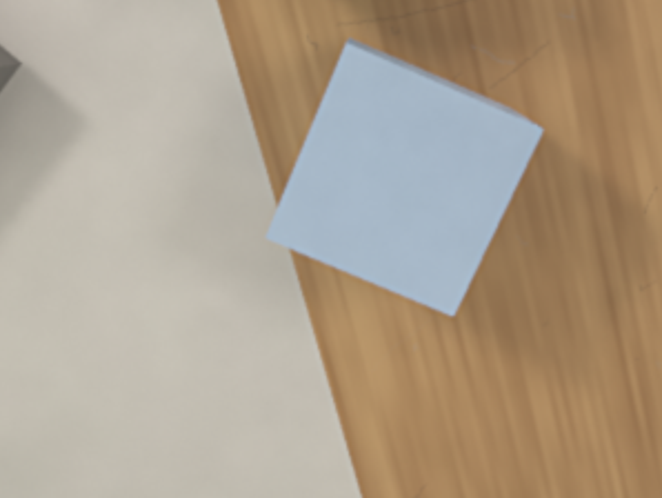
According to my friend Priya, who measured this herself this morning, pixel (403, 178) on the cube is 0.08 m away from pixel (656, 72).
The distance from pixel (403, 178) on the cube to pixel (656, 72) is 0.08 m.
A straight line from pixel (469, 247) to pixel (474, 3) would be 0.07 m long.
